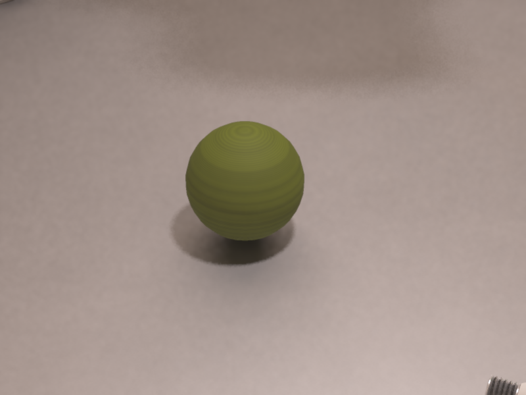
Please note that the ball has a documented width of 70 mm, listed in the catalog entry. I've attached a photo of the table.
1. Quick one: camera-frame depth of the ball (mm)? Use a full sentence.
Along the camera's viewing axis, the ball is 603 mm out.
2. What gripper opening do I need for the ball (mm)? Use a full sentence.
The physical width of the ball comes out to 70 mm.
